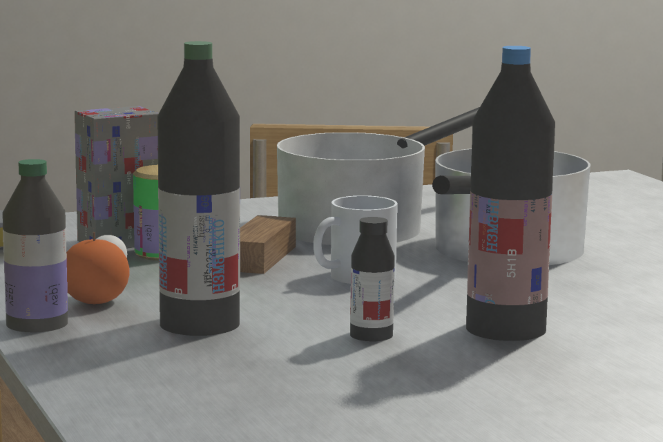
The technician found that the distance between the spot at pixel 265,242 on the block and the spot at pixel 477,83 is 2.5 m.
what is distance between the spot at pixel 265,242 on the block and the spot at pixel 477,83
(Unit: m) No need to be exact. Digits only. 2.5
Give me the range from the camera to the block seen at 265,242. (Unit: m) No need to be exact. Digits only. 2.1
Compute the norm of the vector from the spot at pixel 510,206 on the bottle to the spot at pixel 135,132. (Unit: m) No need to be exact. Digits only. 0.6
